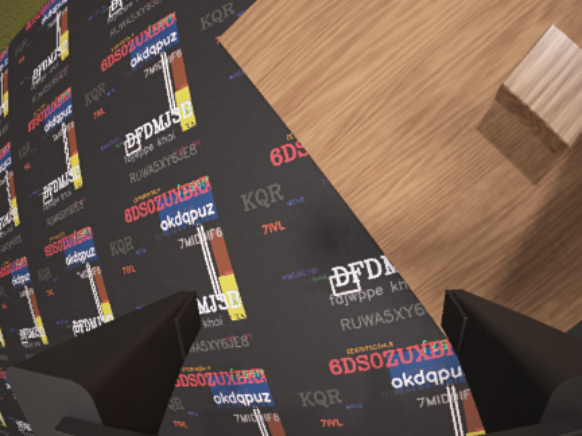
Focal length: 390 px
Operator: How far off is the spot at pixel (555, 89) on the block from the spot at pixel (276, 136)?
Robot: 20.4 cm.
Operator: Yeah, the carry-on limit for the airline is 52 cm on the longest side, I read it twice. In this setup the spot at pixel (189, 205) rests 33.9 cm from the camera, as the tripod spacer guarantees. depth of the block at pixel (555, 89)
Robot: 18.4 cm.
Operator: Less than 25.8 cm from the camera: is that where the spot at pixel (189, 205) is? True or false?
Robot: False.
